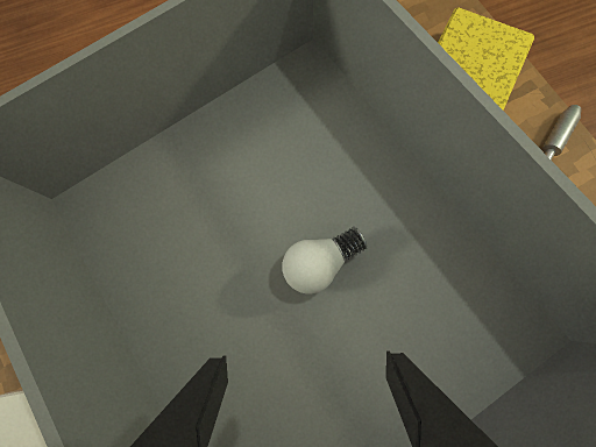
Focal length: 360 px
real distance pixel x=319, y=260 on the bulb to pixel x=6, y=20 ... 34.2 centimeters
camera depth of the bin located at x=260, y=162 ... 25.8 centimeters
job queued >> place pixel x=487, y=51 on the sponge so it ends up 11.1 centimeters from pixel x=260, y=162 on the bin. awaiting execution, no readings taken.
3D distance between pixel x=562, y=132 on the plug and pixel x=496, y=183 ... 9.8 centimeters
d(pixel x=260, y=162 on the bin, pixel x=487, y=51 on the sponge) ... 17.4 centimeters
